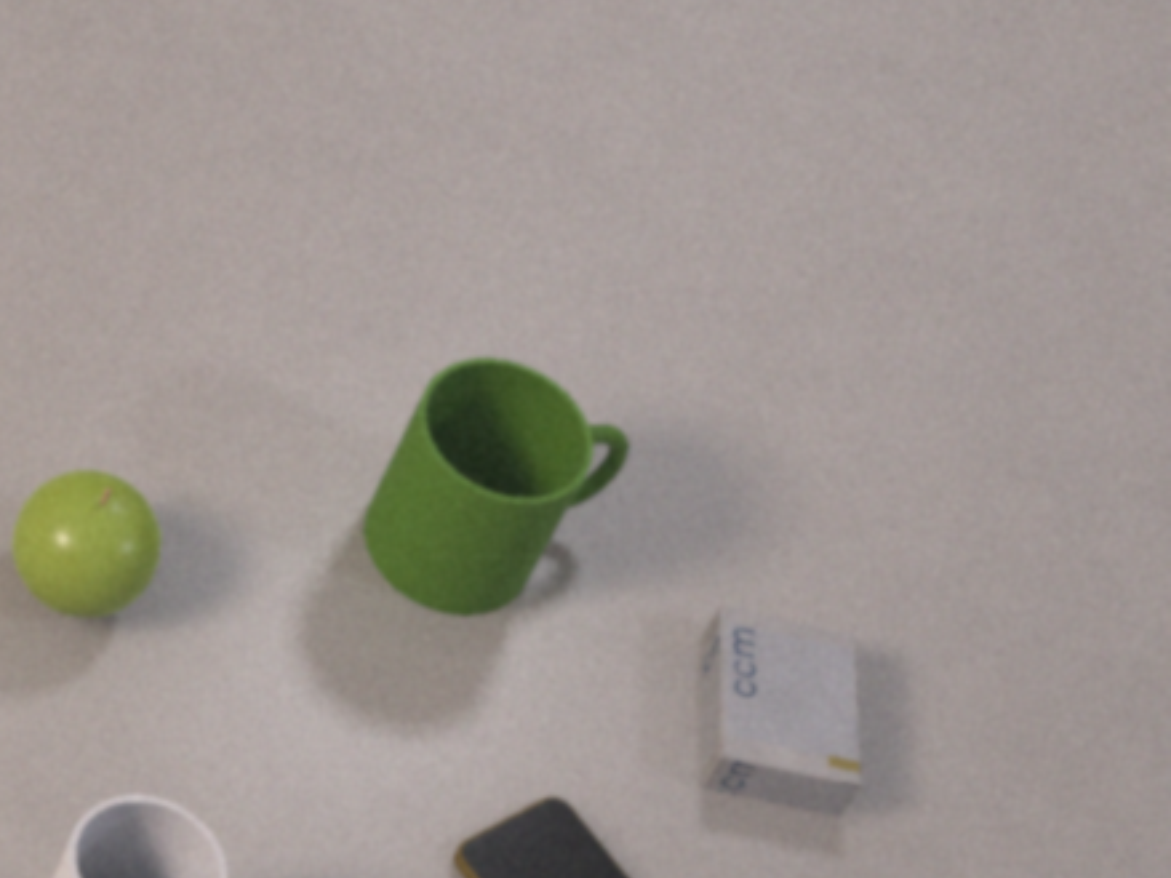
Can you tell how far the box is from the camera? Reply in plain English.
The camera sees the box at a depth of 205 centimetres.
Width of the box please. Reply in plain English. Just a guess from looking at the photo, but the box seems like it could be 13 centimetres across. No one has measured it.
Measured across, the box comes to 8 centimetres.
